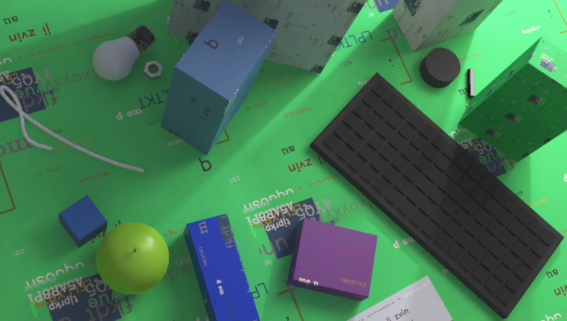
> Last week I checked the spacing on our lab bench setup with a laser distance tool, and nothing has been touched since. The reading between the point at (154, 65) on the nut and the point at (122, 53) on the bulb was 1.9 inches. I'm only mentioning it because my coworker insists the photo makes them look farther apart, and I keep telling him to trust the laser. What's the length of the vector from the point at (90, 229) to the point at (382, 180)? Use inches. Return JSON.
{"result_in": 11.9}
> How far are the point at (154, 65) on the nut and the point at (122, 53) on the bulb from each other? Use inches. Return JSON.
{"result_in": 1.9}
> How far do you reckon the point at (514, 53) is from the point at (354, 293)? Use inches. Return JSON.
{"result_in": 14.2}
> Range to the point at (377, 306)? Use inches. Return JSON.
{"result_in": 33.9}
